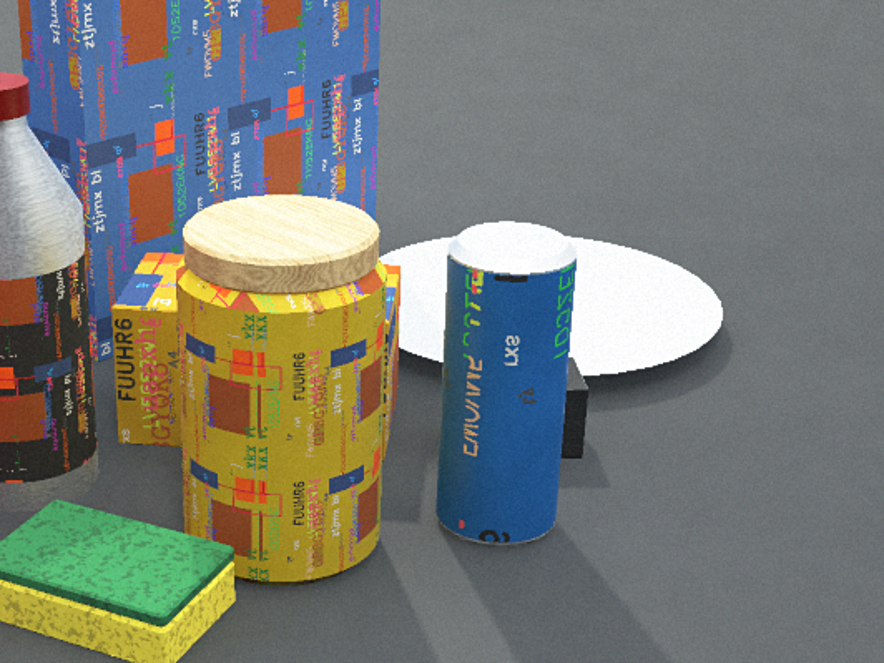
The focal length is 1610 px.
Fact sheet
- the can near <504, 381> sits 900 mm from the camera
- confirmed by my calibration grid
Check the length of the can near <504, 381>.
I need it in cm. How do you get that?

Depth = 90.0 cm, as given
Edges: (497, 547), (513, 224)
Apparent span = sqrt((513 - 497)**2 + (547 - 224)**2) = 323 px
Actual span = depth * apparent span / focal length = 90.0 * 323 / 1610 = 18.1 cm
